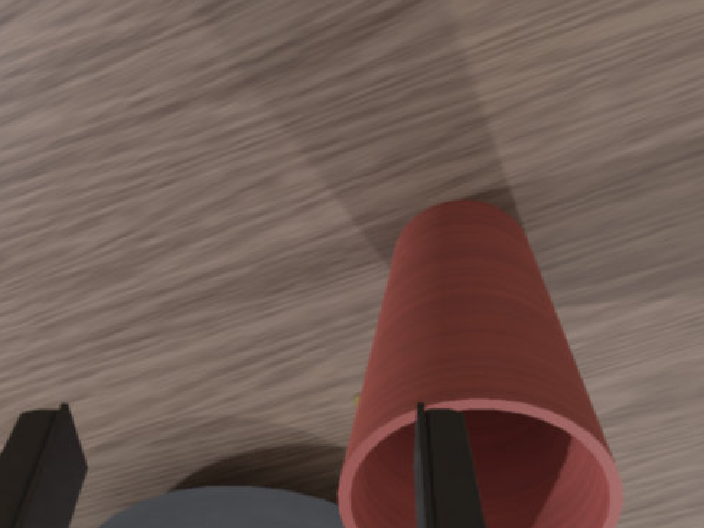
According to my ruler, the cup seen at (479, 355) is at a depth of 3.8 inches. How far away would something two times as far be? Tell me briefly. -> That comes to 7.6 inches.
